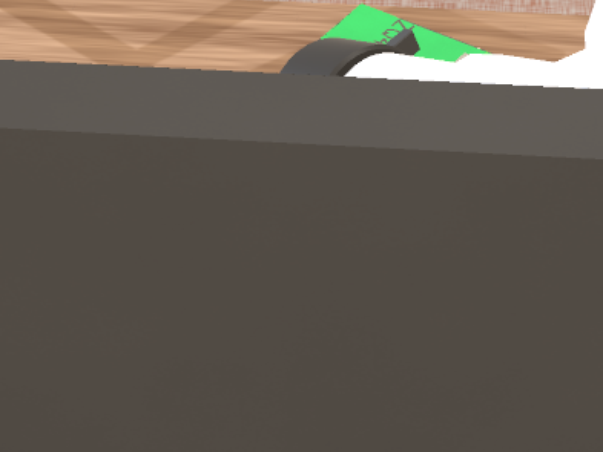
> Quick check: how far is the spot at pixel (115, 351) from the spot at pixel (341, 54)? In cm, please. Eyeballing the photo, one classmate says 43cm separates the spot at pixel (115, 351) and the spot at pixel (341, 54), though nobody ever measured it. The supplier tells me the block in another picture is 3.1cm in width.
40.3cm.
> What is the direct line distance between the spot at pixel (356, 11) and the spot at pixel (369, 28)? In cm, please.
2cm.
